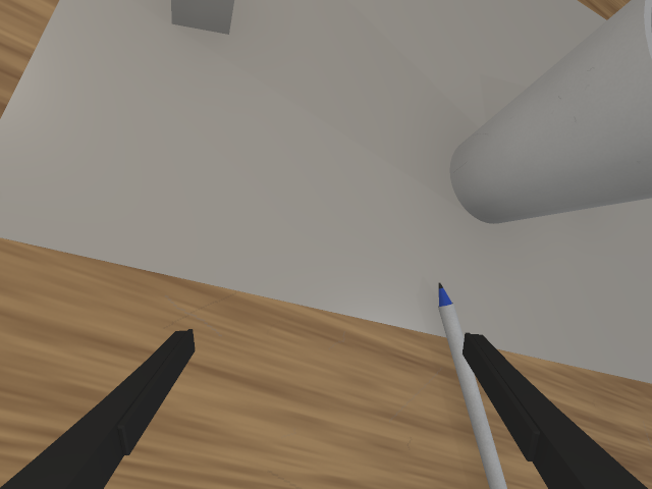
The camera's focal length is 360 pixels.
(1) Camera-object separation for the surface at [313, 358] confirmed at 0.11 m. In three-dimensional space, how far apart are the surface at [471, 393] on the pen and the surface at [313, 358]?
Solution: 0.06 m
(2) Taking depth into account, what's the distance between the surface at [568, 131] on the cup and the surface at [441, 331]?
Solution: 0.07 m
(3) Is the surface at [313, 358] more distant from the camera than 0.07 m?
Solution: yep
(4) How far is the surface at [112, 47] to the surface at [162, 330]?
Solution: 0.08 m
